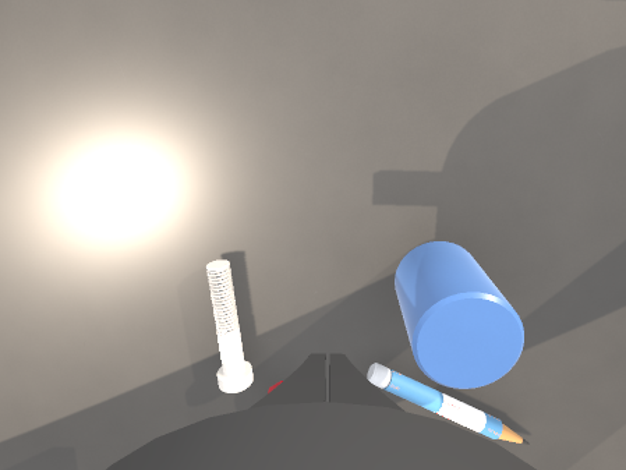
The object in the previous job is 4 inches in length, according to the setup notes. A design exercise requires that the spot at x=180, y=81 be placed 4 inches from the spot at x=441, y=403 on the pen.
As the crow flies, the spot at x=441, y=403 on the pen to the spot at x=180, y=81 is 7 inches.
